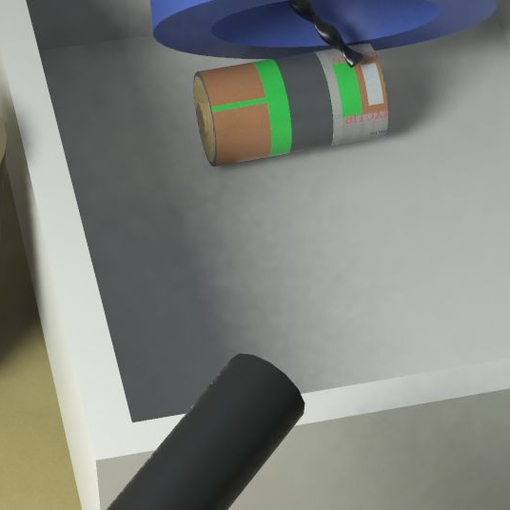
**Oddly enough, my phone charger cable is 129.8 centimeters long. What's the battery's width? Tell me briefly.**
Probably around 3.2 centimeters.

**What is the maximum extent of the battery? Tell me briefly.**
6.5 centimeters end to end.

